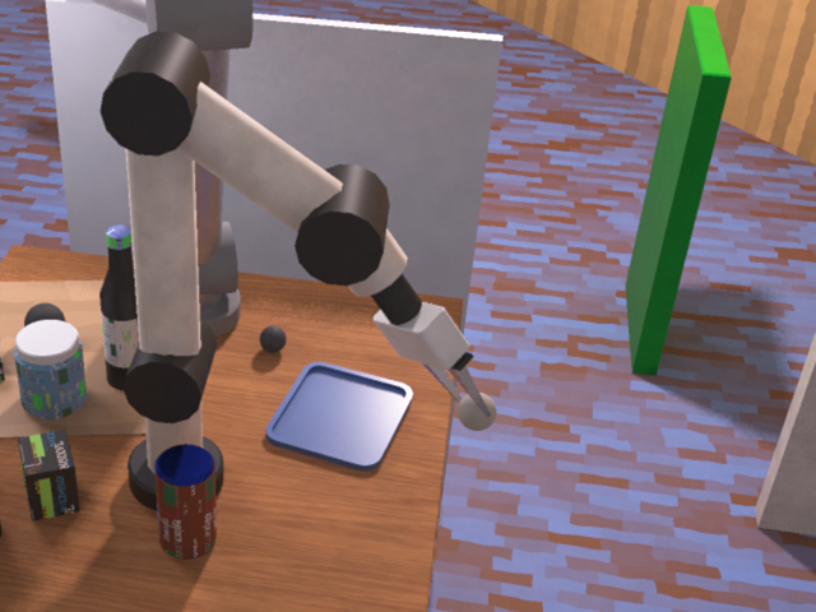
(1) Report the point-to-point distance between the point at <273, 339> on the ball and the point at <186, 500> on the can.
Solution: Somewhere around 39 cm.
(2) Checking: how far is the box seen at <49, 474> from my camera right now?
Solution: 138 cm from the camera.
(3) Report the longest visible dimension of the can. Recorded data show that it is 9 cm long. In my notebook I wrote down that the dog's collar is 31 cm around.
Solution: 9 cm end to end.
